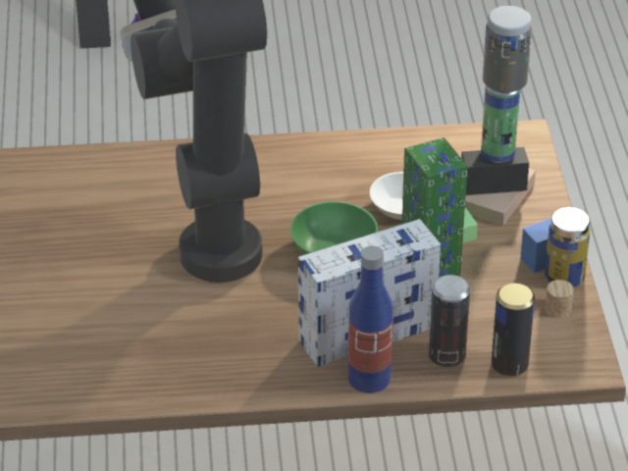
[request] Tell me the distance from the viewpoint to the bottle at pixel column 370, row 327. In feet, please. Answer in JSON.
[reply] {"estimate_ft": 8.9}
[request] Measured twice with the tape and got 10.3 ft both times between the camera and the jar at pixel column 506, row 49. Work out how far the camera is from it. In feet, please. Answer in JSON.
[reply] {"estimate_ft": 10.3}
